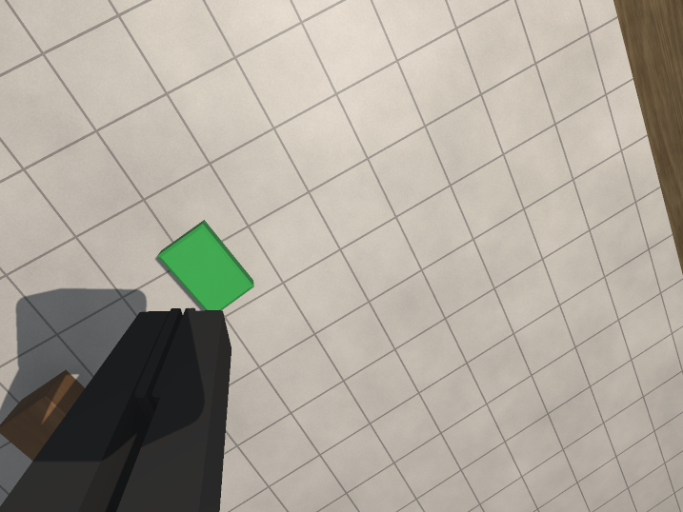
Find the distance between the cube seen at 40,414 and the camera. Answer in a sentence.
It's 200 mm away.
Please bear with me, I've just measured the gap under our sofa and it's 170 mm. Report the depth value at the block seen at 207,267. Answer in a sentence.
I'd say 213 mm.
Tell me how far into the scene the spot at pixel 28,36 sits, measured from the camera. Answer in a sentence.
I'd say 187 mm.
